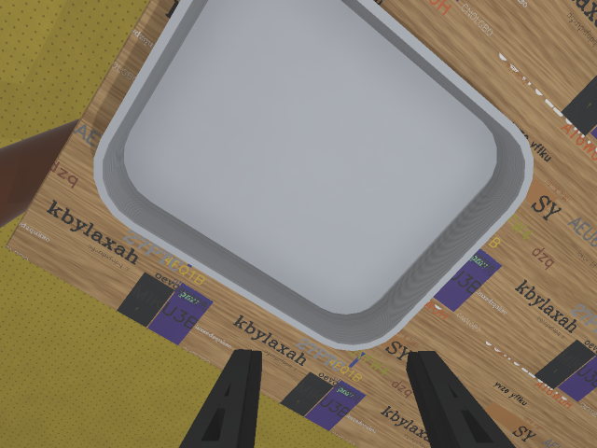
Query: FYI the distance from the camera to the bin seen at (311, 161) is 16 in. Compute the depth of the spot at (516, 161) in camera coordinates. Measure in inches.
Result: 15 in
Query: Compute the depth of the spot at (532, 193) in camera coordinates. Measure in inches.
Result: 17 in
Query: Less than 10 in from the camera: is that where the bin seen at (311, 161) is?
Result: nope
